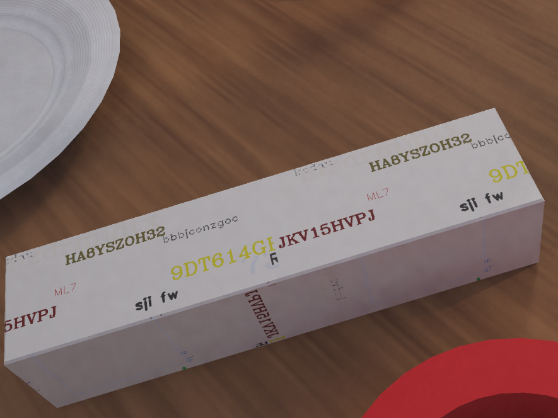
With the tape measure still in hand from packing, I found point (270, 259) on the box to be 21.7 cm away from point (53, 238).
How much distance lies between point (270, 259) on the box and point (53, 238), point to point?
21.7 cm.
